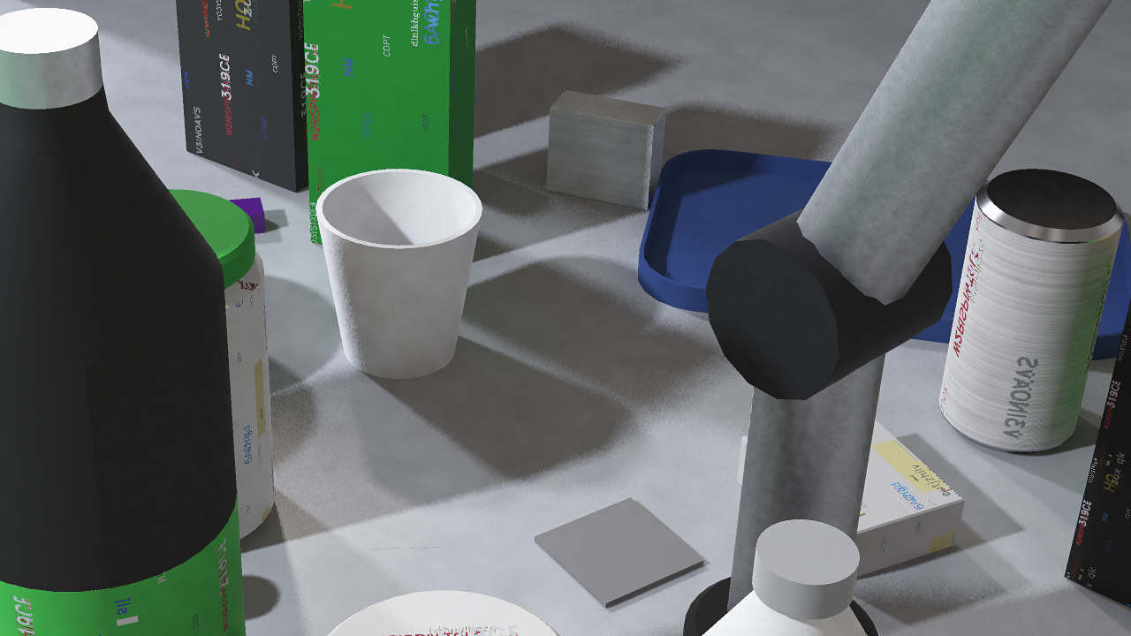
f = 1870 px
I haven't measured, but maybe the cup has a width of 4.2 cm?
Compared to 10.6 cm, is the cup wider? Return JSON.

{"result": false}

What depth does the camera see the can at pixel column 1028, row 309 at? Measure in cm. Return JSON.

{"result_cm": 84.2}

